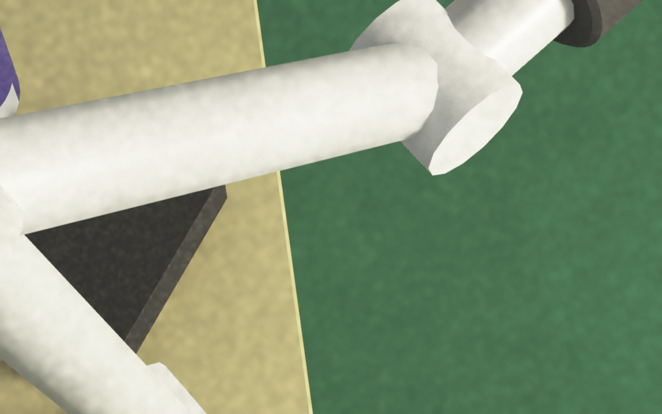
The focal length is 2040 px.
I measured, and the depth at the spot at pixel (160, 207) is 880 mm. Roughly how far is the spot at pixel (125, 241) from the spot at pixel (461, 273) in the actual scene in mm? 532 mm
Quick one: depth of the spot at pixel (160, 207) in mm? 880 mm
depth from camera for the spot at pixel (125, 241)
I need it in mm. 874 mm
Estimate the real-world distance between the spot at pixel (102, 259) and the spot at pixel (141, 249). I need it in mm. 17 mm
